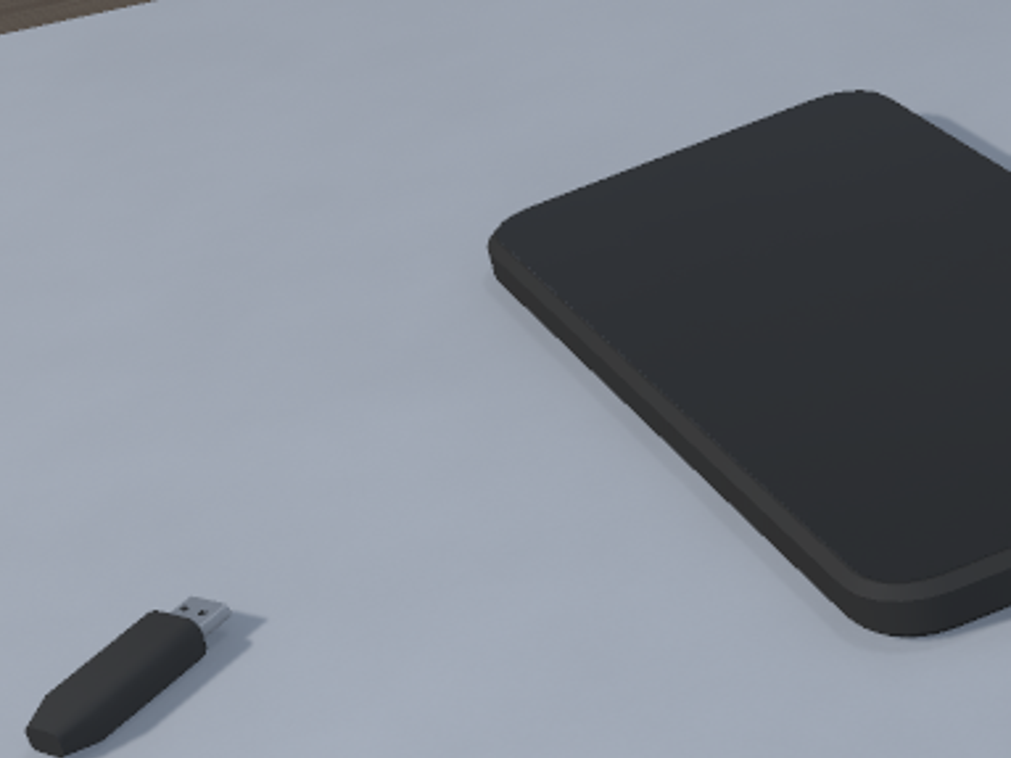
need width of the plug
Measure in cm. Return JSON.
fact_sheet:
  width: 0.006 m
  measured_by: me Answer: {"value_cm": 0.6}
